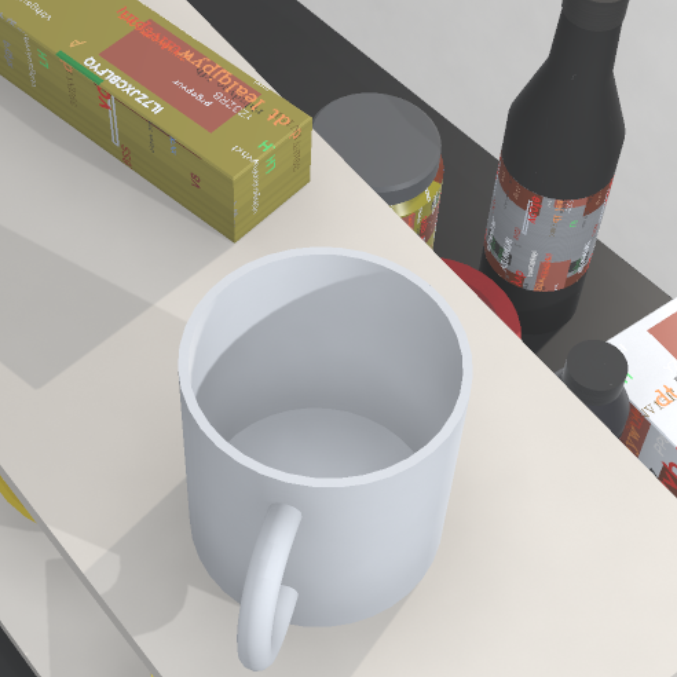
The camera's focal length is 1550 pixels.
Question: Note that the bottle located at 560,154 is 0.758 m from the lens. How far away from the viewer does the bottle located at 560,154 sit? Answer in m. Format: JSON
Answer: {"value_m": 0.758}

